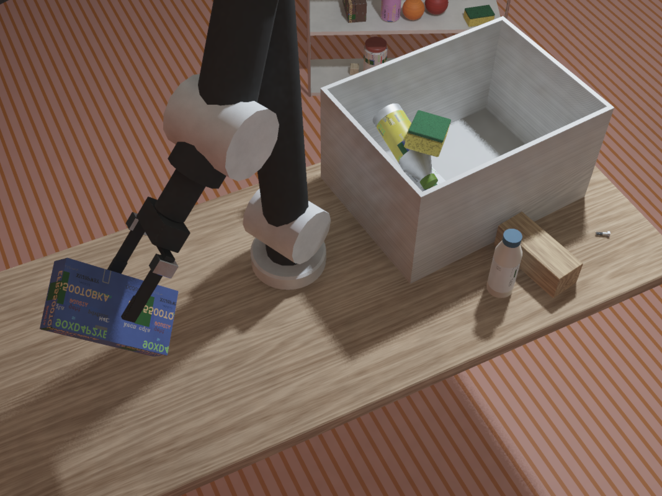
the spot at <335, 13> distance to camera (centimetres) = 301.6
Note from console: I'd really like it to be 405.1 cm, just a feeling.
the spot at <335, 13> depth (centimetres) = 301.6
